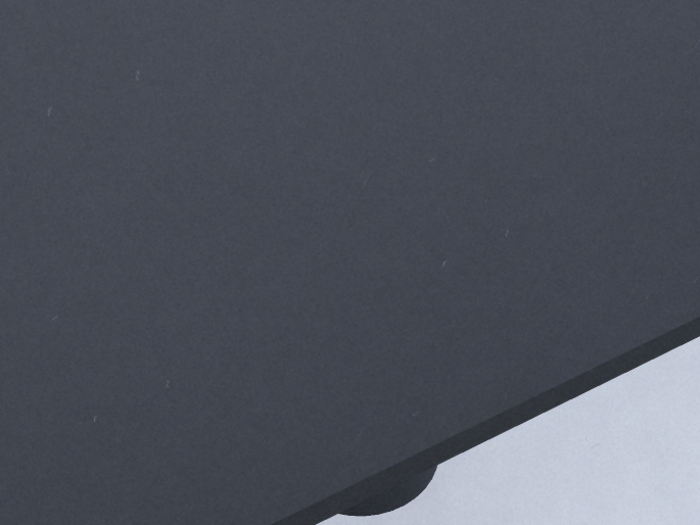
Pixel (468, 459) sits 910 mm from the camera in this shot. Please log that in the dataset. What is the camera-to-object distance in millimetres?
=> 910
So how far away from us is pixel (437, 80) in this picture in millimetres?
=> 526
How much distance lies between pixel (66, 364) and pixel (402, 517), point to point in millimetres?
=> 392
